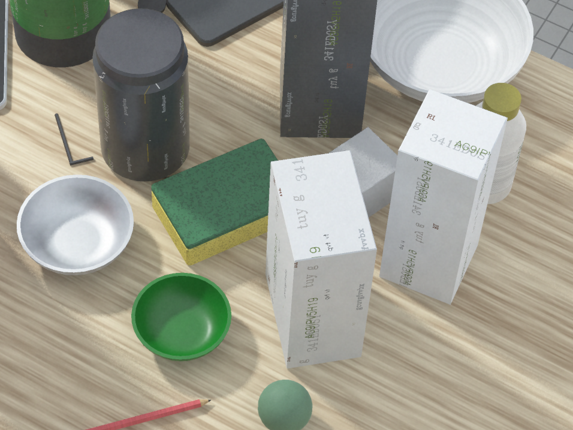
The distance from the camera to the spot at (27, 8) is 151 centimetres.
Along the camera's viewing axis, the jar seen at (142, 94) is 139 centimetres out.
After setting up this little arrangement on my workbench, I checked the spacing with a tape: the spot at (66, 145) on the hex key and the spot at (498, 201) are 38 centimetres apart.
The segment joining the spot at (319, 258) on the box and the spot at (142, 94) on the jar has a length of 23 centimetres.
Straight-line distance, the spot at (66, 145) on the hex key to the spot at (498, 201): 38 centimetres.
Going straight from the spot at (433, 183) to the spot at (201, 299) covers 23 centimetres.
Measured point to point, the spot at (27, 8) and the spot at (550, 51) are 109 centimetres apart.
